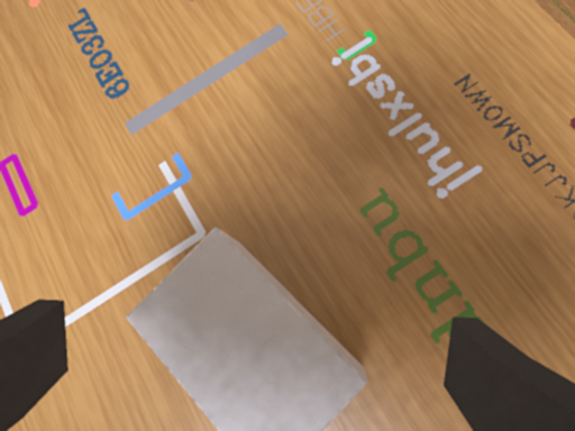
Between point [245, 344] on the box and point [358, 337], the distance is 1.9 inches.
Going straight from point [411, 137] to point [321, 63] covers 2.1 inches.
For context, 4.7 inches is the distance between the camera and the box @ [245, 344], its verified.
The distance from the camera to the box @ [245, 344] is 4.7 inches.
